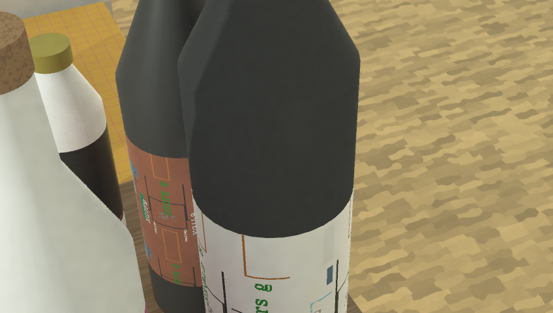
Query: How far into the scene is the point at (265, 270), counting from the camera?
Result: About 41.5 cm.
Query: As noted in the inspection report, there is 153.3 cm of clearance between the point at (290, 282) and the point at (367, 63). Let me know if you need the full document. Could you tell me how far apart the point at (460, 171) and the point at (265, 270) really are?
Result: About 124.4 cm.
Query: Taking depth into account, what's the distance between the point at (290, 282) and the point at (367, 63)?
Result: 153.3 cm.
